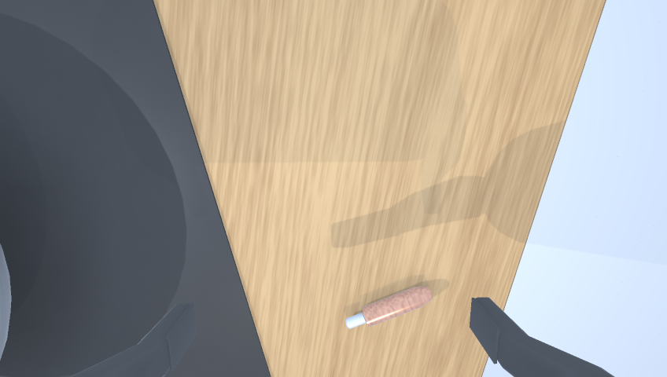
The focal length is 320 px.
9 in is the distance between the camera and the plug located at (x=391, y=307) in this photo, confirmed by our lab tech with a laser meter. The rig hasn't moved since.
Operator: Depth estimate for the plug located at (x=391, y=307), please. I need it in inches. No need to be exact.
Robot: 9 in
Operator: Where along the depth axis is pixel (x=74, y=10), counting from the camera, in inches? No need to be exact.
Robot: 8 in
